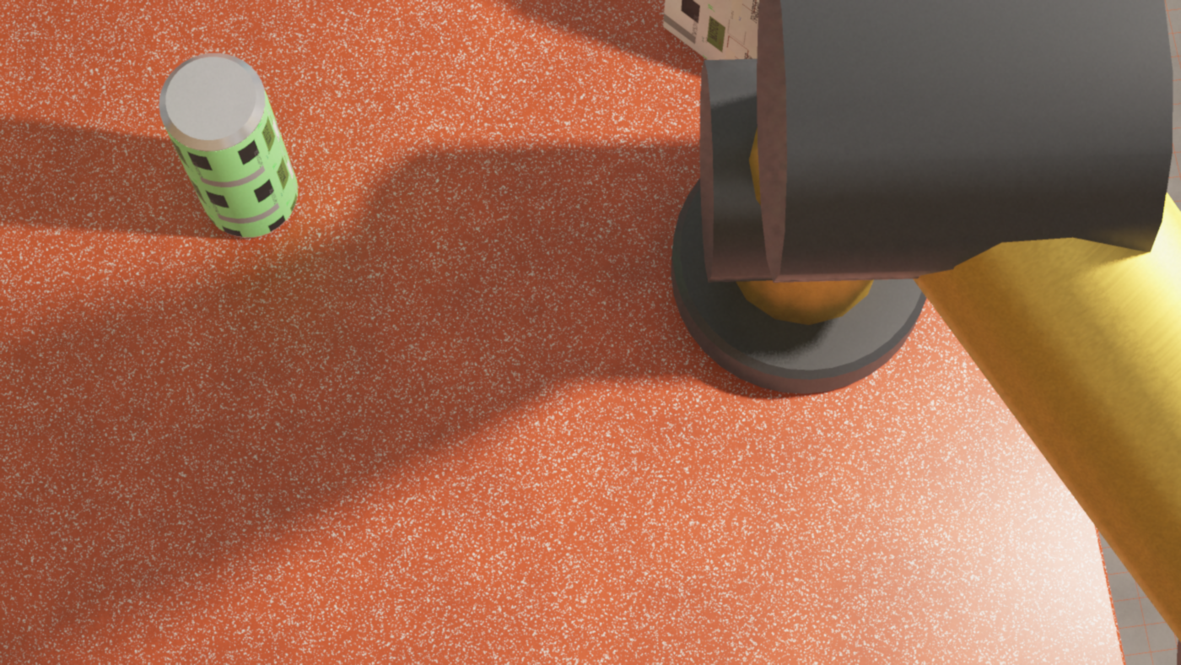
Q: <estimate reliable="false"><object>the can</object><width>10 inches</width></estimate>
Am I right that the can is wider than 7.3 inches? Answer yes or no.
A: No
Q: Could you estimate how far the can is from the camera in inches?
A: About 42.9 inches
